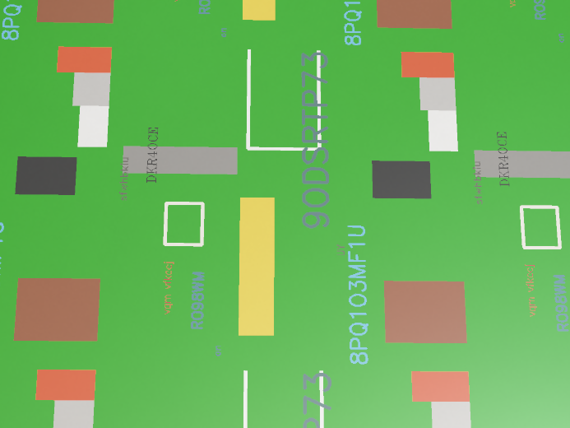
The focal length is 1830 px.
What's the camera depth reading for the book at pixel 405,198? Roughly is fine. 0.41 m or so.
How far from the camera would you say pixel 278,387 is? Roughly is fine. I'd say 0.39 m.
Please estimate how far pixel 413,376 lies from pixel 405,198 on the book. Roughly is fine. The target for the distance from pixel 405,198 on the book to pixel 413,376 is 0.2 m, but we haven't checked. My estimate is 0.04 m.
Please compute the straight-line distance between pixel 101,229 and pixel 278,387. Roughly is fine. ~0.05 m
